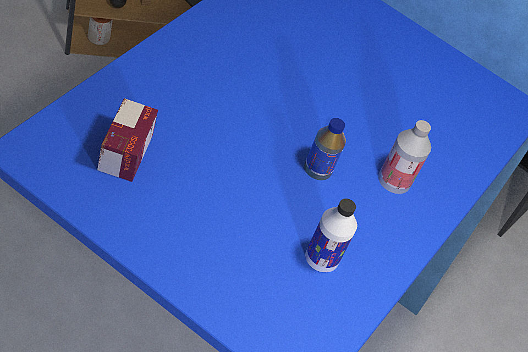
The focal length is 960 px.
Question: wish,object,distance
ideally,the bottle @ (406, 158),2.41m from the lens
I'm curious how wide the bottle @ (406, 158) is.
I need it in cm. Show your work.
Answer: Distance from the camera ≈ 186.5 cm
Opposite edges: (392, 147), (422, 164)
Span in pixels = √((422 - 392)² + (164 - 147)²) = 34 px
True span = distance from the camera × span in pixels / focal length = 186.5 × 34 / 960 = 6.6 cm
